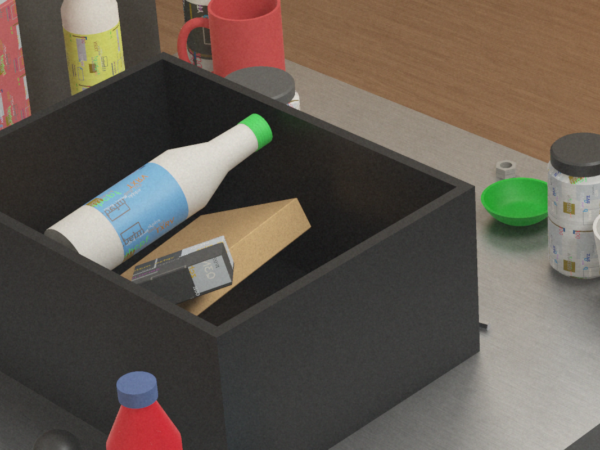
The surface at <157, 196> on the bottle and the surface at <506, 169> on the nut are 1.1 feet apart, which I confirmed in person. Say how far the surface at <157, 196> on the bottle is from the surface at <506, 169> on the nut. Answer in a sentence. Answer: I get 1.1 feet.
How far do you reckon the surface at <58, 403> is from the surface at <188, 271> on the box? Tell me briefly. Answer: 0.5 feet
